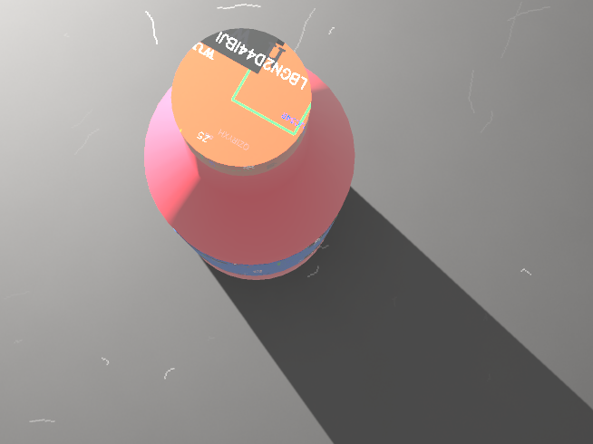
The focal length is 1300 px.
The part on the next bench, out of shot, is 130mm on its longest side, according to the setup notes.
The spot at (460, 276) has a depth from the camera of 506mm.
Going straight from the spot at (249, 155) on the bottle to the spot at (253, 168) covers 5mm.
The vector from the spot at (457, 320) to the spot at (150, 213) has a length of 126mm.
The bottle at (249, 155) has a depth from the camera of 276mm.
